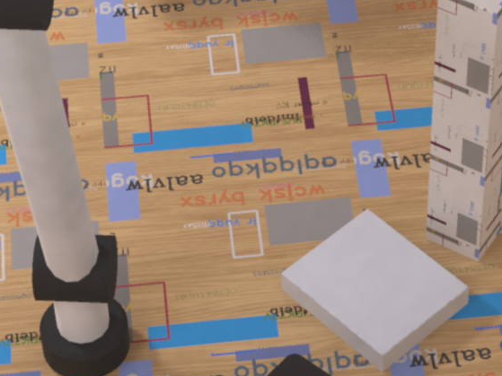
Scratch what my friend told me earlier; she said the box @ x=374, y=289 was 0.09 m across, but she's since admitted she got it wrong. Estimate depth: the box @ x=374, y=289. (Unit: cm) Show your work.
Physical size ≈ 12.9 cm
Edges: (320, 243), (429, 333)
Size in pixels = √((429 - 320)² + (333 - 243)²) = 141 px
Focal length ≈ 2120 px
Depth = focal length · physical size / size in pixels = 2120 · 12.9 / 141 = 194.0 cm
